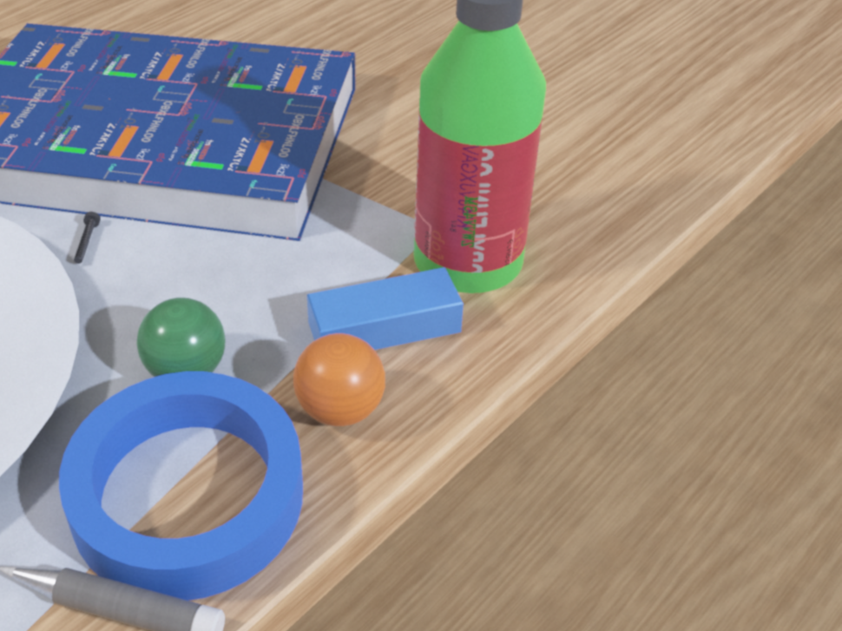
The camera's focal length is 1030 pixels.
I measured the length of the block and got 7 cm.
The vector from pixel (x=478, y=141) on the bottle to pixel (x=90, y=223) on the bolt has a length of 22 cm.
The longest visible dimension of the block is 7 cm.
